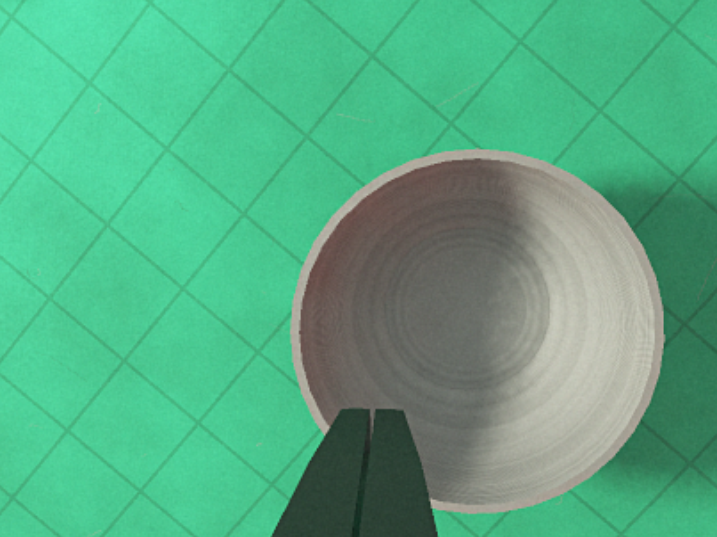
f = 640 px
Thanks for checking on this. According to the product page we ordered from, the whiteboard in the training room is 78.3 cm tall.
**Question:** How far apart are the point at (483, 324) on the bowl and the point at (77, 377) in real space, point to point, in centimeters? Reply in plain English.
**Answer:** About 17.2 cm, straight-line.

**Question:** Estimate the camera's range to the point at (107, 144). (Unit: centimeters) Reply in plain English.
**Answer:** I'd estimate 26.4 cm.

